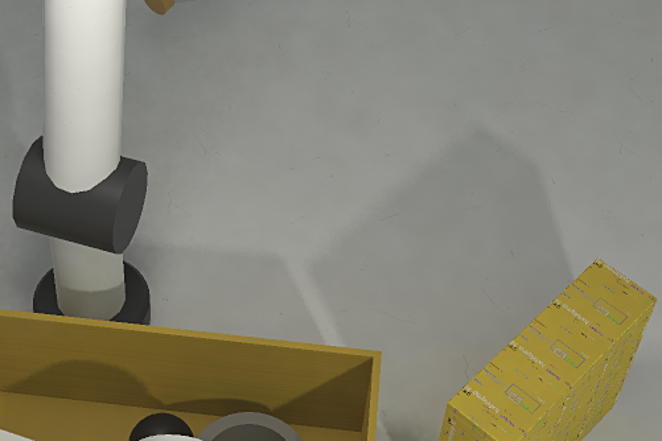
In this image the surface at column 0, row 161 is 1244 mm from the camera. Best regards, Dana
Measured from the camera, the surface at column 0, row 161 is 1244 mm away.
